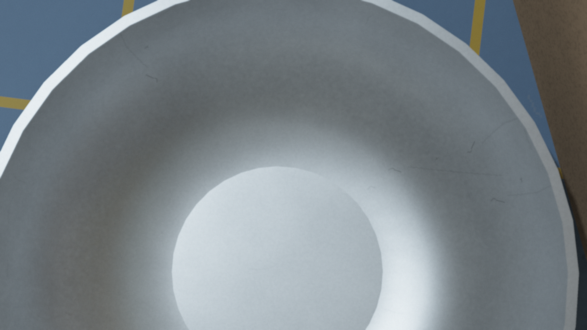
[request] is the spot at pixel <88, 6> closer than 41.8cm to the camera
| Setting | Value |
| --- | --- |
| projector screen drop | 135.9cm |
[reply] yes
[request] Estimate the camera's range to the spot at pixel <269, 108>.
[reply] 34.4cm
